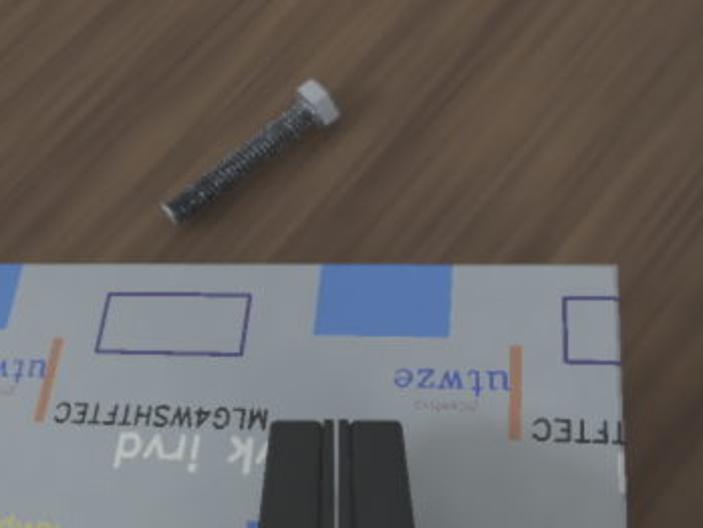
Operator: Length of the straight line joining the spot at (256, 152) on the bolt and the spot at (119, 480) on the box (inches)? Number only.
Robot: 4
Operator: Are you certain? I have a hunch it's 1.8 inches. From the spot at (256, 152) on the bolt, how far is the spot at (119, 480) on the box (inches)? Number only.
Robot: 4
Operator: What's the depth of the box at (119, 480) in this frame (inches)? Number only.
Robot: 7.7
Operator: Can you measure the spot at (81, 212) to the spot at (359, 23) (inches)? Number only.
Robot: 3.8
